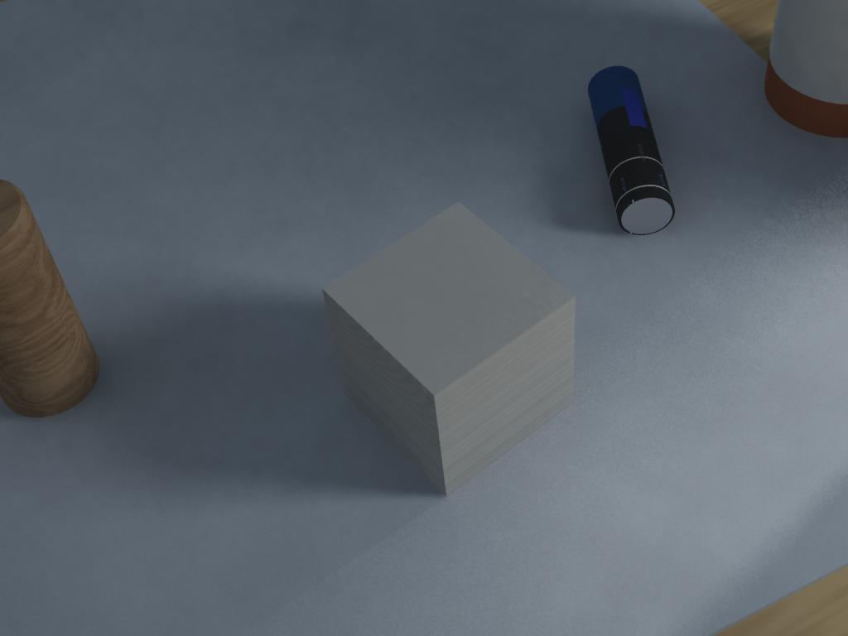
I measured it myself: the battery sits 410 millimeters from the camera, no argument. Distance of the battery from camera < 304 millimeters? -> no
